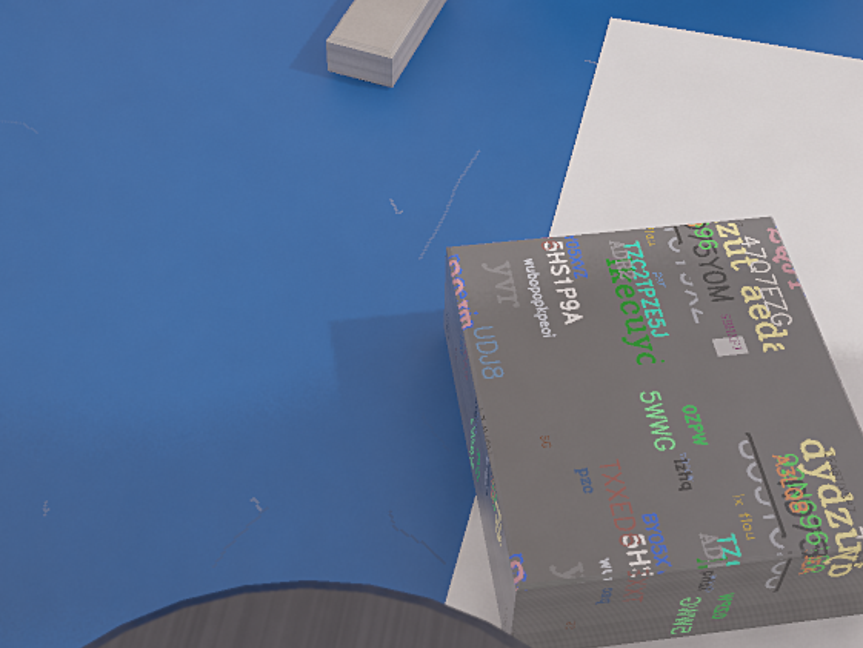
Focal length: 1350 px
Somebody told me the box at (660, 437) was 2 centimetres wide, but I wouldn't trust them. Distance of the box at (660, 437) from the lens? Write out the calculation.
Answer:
Physical span ≈ 7.5 cm
Endpoints: (469, 454), (850, 405)
Apparent span = √((850 - 469)² + (454 - 405)²) = 384 px
Distance = focal length · physical span / apparent span = 1350 · 7.5 / 384 = 26.4 cm
